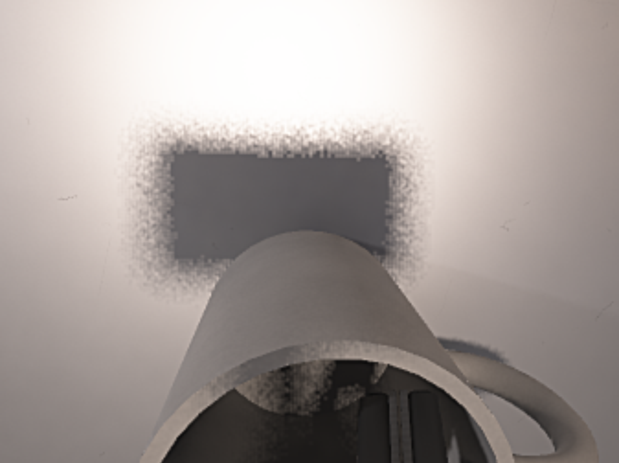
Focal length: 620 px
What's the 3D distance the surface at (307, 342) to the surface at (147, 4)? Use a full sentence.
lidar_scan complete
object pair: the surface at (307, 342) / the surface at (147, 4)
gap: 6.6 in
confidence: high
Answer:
The vector from the surface at (307, 342) to the surface at (147, 4) has a length of 6.6 in.
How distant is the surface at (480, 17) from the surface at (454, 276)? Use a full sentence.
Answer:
The surface at (454, 276) and the surface at (480, 17) are 4.2 in apart.
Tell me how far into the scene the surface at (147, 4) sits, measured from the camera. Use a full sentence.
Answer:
In camera coordinates, the surface at (147, 4) has a depth of 9.4 in.
